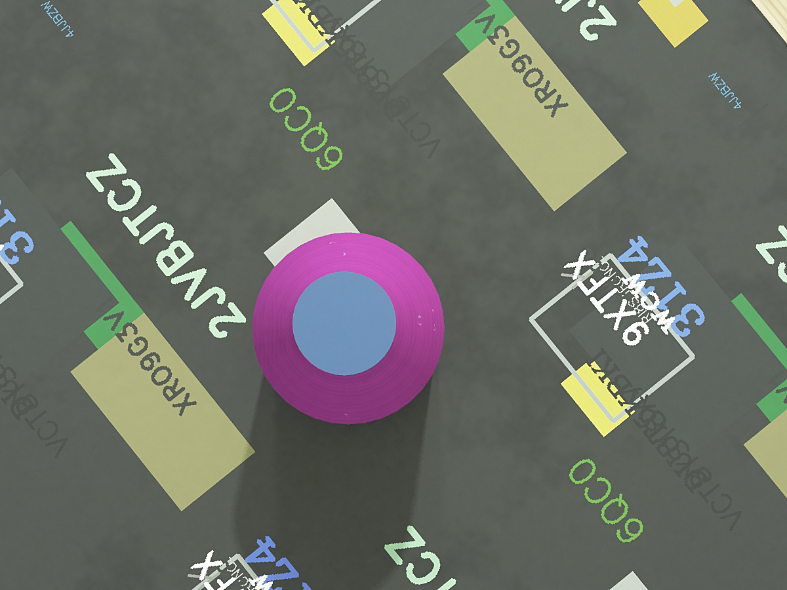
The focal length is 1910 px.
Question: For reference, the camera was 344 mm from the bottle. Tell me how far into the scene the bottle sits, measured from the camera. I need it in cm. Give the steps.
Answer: Depth = 34.4 cm (your figure)
So the depth is 34.4 cm.
